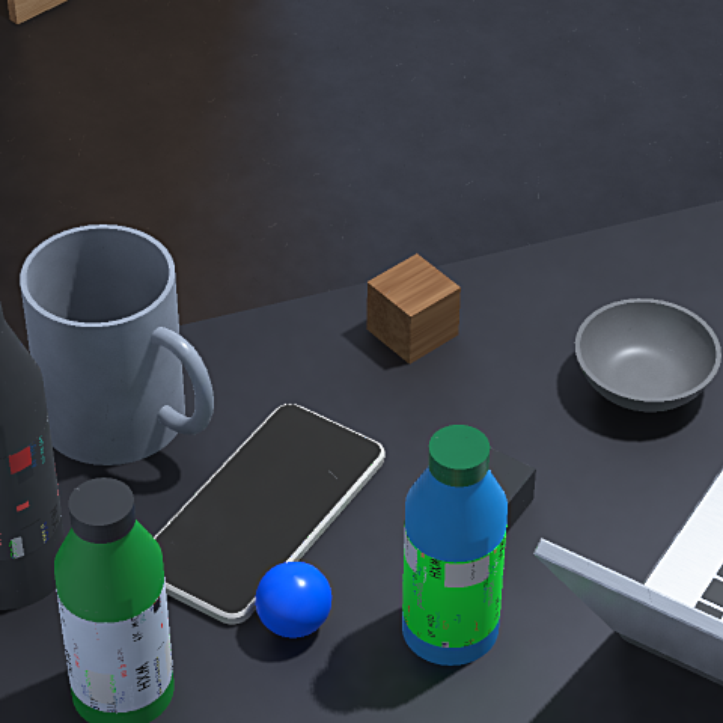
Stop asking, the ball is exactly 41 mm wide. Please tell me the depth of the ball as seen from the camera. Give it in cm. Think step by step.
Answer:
Physical size = 4.1 cm (your figure)
Opposite edges: (256, 599), (330, 599)
Apparent size = 330 − 256 = 74 px
Focal length ≈ 2240 px
Distance from the camera = focal length × physical size / apparent size = 2240 × 4.1 / 74 = 124.1 cm
